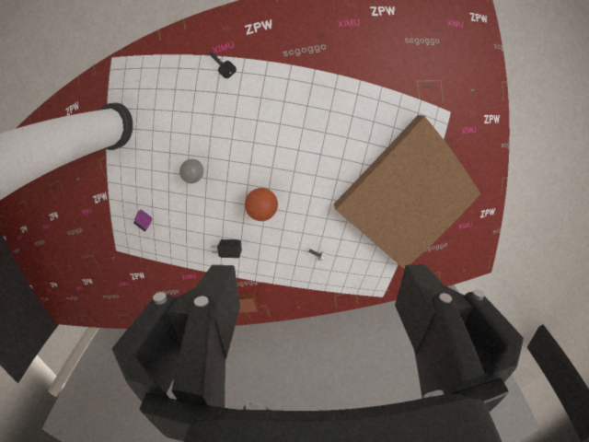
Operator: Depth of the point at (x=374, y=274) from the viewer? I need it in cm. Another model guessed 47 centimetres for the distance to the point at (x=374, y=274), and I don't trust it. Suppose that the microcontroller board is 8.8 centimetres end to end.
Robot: 53.8
